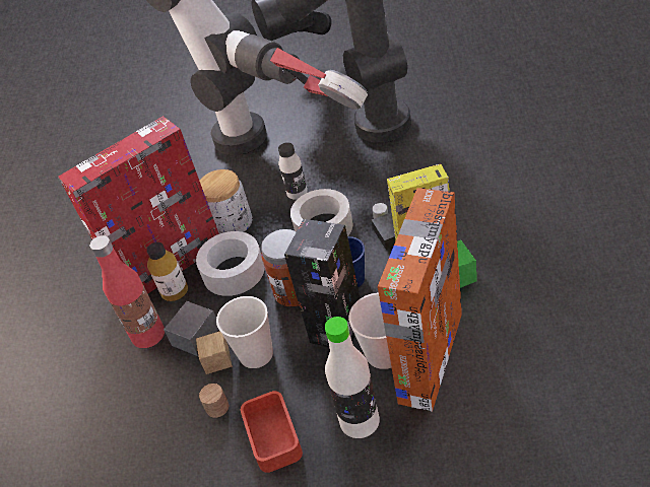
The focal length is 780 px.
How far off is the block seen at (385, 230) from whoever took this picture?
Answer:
Close to 140.2 cm.
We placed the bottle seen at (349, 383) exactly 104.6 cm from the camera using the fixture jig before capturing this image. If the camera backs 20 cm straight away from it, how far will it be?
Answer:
That comes to 124.6 cm.
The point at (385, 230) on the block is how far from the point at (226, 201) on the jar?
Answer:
Straight line: 29.5 cm.
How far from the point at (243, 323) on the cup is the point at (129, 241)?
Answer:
25.1 cm
